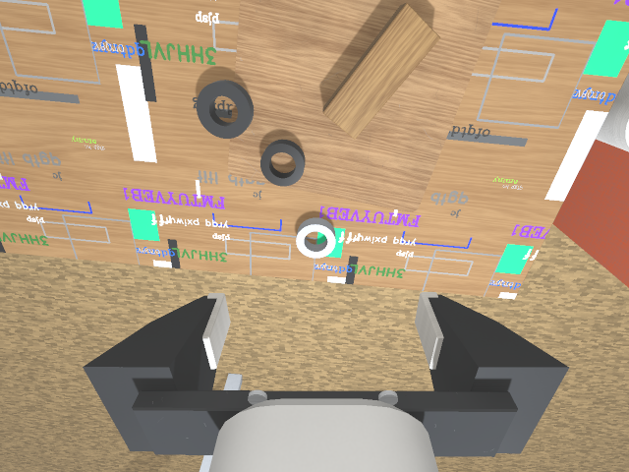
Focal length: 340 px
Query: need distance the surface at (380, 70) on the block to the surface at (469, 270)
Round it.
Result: 0.31m.
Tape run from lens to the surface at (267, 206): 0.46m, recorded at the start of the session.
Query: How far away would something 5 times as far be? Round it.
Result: 2.3m.
